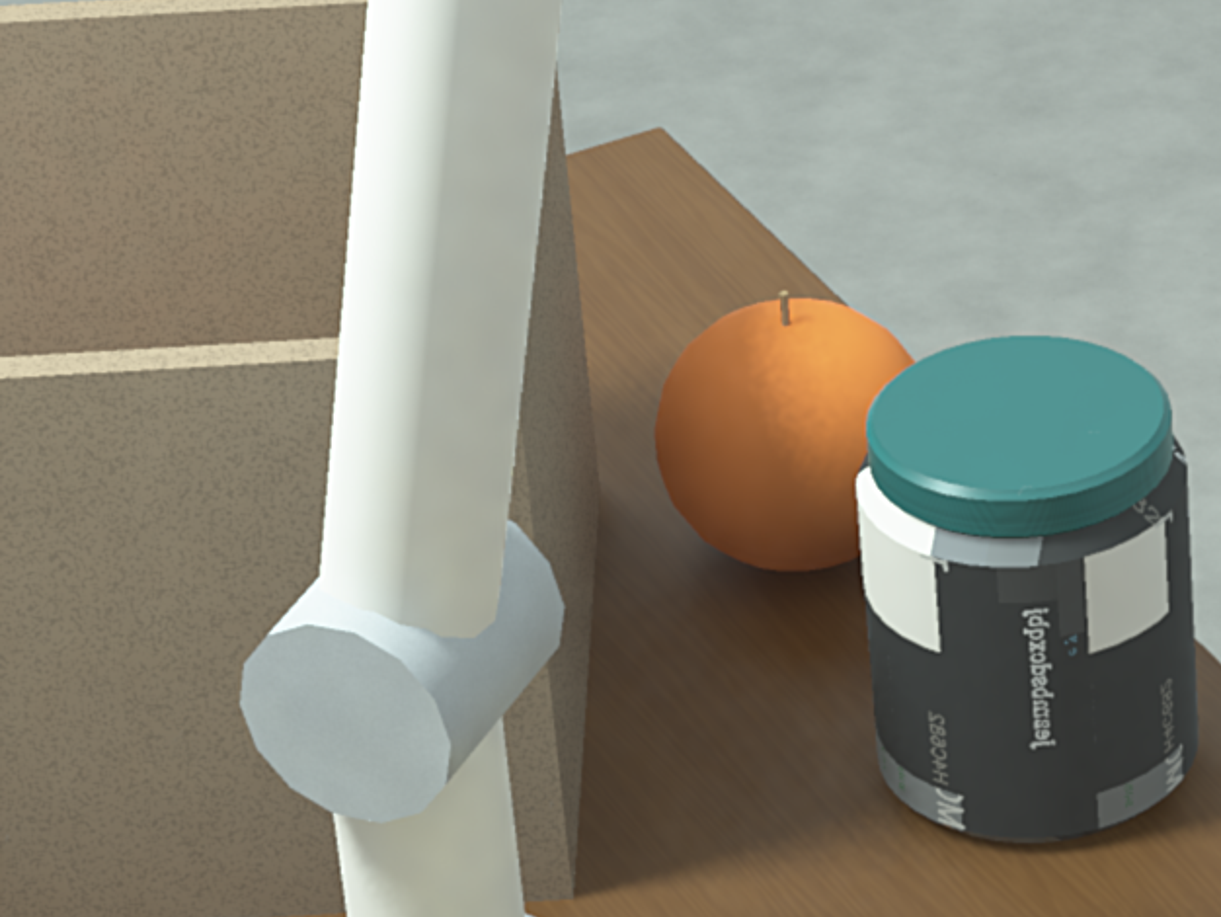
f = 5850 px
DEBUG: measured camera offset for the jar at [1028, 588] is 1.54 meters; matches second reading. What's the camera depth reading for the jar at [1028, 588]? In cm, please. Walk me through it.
Distance = 154.0 cm (your figure)
Answer: 154.0 cm
